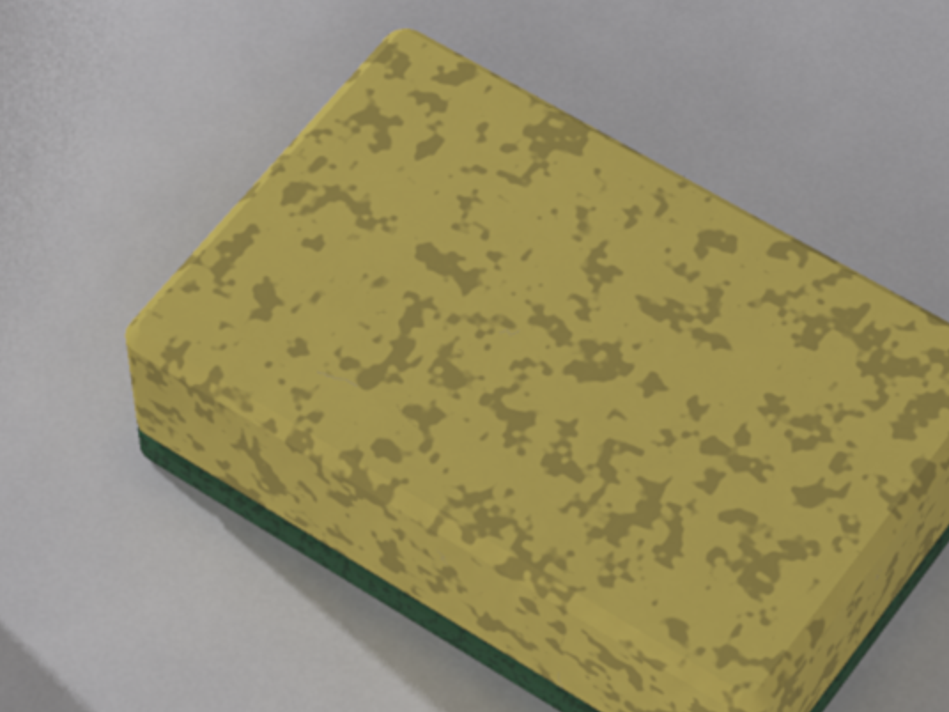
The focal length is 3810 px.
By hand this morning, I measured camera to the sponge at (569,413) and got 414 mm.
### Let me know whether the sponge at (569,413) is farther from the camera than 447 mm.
No

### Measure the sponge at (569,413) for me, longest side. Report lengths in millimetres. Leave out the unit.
87

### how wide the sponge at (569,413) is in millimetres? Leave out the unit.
59

